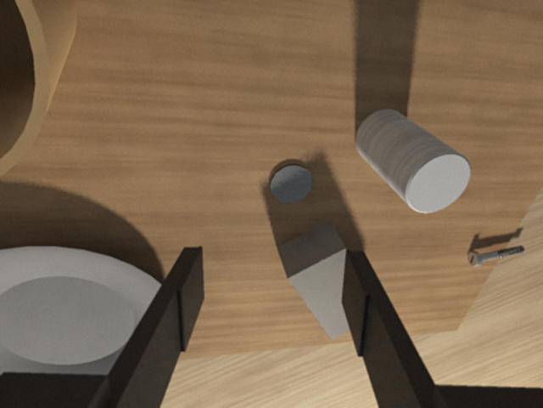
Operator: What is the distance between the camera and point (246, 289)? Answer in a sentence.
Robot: I'd estimate 25.1 centimetres.
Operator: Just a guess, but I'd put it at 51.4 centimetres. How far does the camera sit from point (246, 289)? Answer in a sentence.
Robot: It's roughly 25.1 centimetres from the lens.
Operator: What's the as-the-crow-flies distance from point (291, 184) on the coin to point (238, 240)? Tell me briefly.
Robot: 5 centimetres
